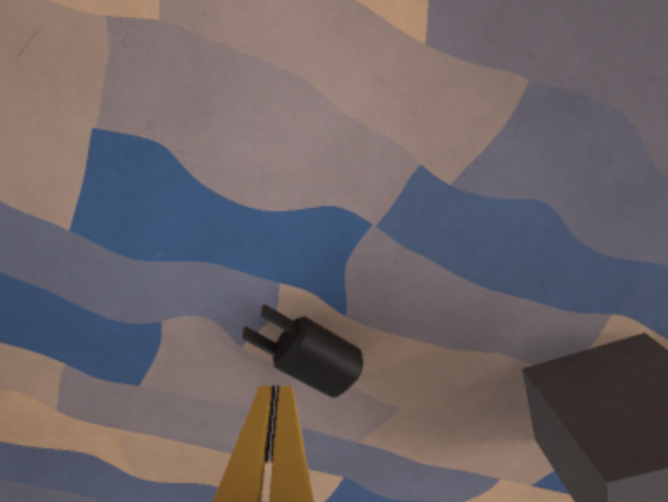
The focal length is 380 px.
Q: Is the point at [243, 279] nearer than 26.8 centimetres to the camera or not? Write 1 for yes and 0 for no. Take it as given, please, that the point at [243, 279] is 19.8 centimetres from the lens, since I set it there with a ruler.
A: 1
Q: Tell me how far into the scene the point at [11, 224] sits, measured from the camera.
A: ~17.2 centimetres
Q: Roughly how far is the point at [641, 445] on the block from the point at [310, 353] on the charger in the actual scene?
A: ~16 centimetres
